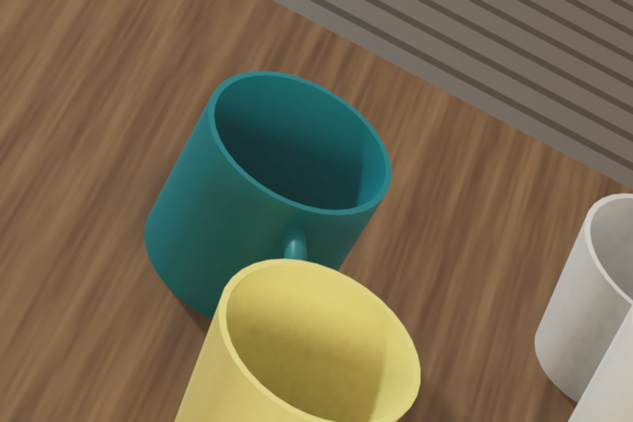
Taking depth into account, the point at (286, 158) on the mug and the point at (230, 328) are 170 mm apart.
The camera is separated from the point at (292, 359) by 880 mm.
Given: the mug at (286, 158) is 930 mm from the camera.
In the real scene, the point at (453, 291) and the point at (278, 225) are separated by 143 mm, point to point.
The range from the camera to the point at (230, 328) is 789 mm.
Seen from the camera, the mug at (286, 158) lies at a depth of 930 mm.
